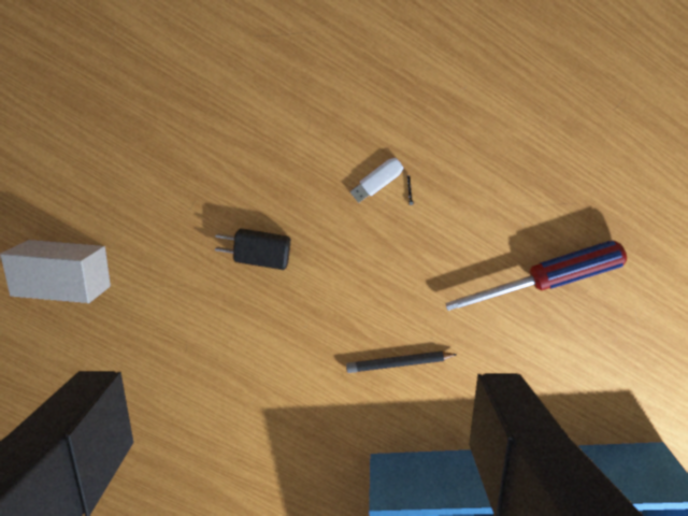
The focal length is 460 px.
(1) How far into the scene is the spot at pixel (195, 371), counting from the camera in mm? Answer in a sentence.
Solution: The camera is separated from the spot at pixel (195, 371) by 472mm.
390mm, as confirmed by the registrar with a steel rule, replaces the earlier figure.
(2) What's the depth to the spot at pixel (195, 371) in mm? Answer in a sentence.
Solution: The distance between the lens and the spot at pixel (195, 371) is 390mm.
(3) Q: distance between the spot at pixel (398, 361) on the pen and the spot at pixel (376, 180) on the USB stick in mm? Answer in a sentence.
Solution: Taking depth into account, the spot at pixel (398, 361) on the pen and the spot at pixel (376, 180) on the USB stick are 145mm apart.
